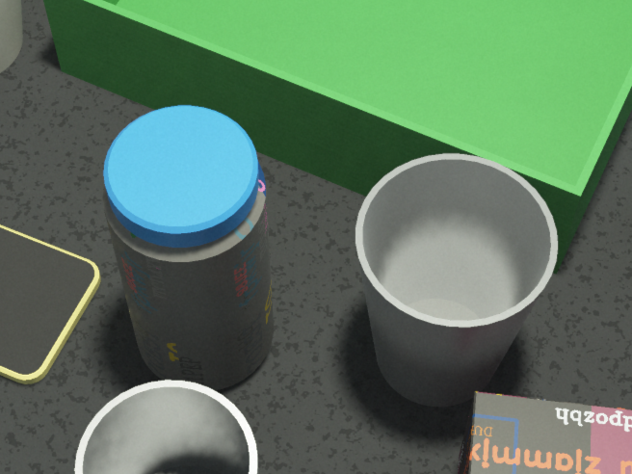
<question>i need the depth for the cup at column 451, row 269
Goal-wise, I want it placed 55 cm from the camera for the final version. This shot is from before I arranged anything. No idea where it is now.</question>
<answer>~67.1 cm</answer>
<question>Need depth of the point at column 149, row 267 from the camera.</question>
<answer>~56.3 cm</answer>
